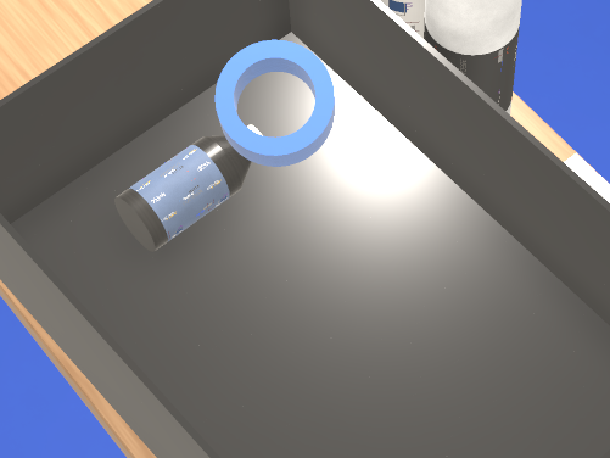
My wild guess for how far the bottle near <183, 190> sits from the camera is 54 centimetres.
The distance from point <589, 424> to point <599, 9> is 156 centimetres.
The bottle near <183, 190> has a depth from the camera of 160 centimetres.
